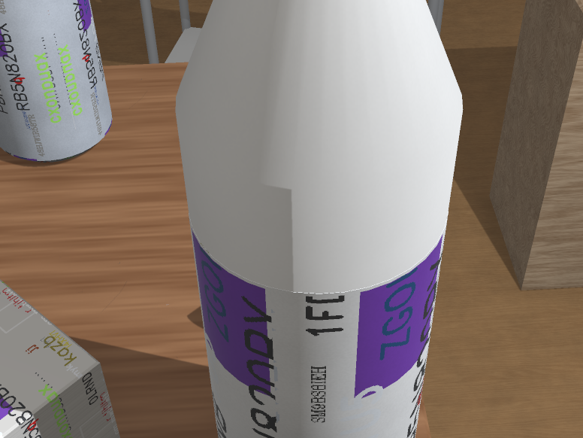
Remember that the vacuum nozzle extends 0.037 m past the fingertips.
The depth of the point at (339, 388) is 0.257 m.
